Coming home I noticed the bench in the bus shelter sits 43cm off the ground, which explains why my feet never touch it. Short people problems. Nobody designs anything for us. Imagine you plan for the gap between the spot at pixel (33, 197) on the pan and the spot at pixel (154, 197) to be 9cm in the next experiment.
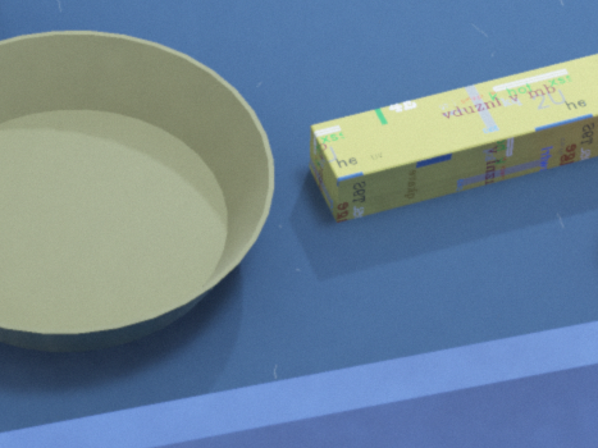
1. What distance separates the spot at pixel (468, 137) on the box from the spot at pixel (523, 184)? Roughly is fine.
5cm
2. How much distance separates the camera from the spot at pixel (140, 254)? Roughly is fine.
177cm
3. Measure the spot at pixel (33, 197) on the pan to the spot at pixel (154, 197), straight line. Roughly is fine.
7cm
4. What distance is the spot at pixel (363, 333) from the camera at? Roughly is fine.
174cm
